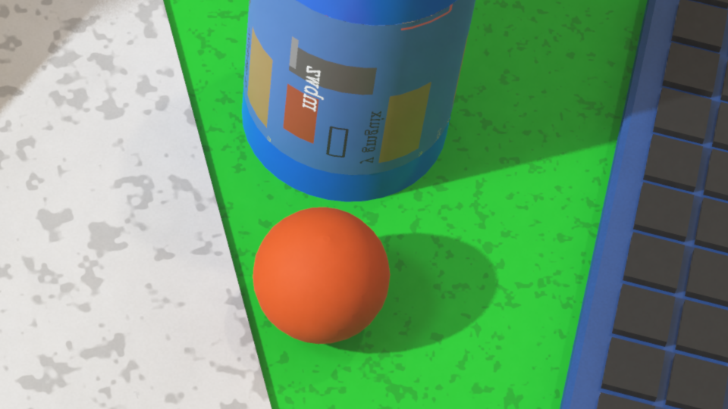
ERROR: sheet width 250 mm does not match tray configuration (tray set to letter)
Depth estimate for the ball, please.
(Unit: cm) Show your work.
True span: about 3.9 cm
Opposite edges: (253, 275), (389, 275)
Apparent span = 389 - 253 = 136 px
Focal length: about 2070 px
Distance = focal length * true span / apparent span = 2070 * 3.9 / 136 = 59.4 cm
